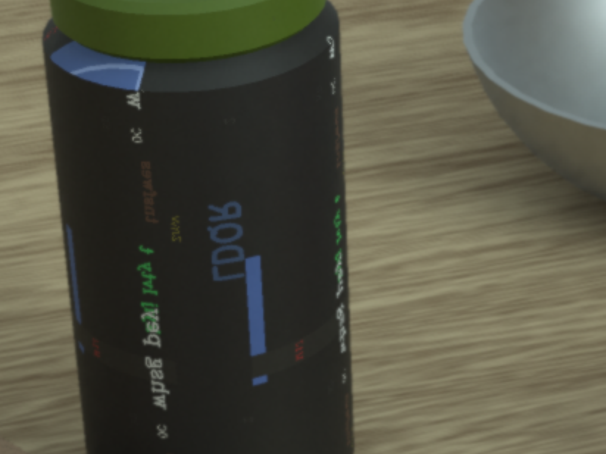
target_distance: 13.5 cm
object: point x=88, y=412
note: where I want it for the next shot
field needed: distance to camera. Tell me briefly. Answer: Its depth is about 56 cm.
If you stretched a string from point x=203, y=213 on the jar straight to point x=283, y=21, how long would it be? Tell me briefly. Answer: approx 5 cm
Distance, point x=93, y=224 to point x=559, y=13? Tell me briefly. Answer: It's about 28.7 cm.
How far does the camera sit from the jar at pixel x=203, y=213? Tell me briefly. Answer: Around 50.8 cm.
